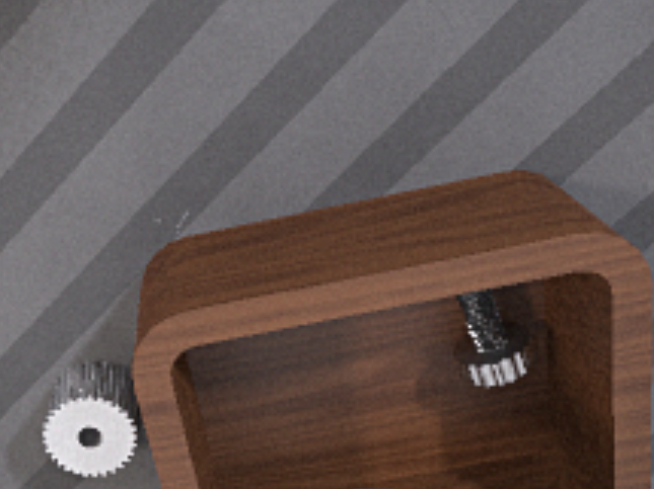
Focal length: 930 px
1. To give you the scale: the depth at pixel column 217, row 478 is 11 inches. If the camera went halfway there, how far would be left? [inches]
5.5 inches
